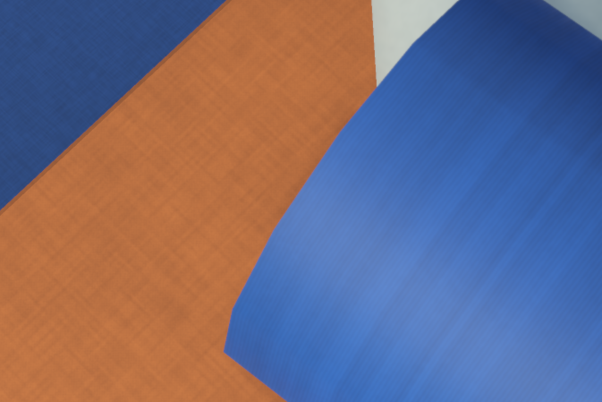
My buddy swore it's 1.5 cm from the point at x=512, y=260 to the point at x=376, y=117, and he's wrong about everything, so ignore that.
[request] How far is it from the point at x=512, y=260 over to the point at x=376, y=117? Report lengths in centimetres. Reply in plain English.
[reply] The straight-line distance between the point at x=512, y=260 and the point at x=376, y=117 is 1.9 cm.
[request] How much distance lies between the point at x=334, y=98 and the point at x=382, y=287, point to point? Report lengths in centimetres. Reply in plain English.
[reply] The point at x=334, y=98 and the point at x=382, y=287 are 34.5 cm apart.
